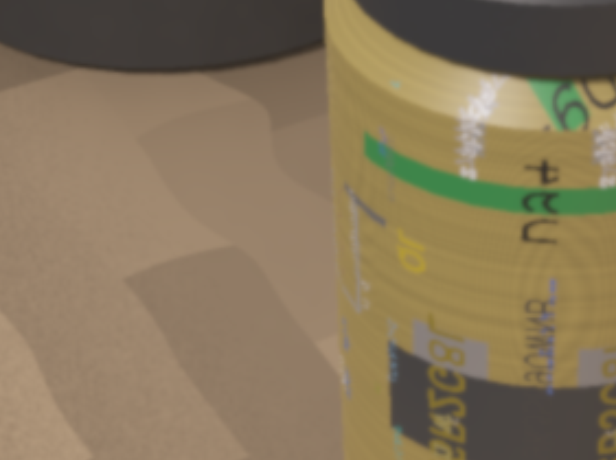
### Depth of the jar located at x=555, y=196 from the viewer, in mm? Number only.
308

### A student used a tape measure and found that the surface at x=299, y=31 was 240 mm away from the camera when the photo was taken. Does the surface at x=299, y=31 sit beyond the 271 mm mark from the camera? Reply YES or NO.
NO

